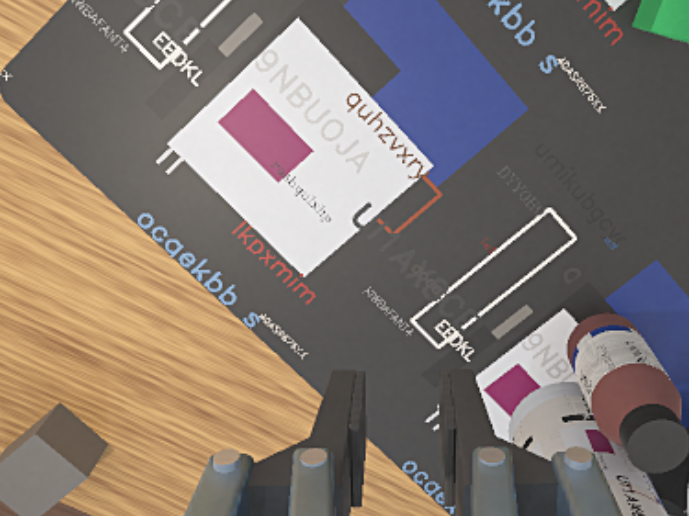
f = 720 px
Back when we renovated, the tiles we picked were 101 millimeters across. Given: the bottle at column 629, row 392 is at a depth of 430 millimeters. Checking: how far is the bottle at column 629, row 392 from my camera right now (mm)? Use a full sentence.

The depth of the bottle at column 629, row 392 is 430 millimeters.

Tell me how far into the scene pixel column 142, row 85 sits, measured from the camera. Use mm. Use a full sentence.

Pixel column 142, row 85 is at a depth of 472 millimeters.

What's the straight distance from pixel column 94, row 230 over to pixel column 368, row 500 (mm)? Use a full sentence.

Between pixel column 94, row 230 and pixel column 368, row 500, the distance is 294 millimeters.

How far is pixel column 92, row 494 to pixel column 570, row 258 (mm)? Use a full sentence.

As the crow flies, pixel column 92, row 494 to pixel column 570, row 258 is 414 millimeters.

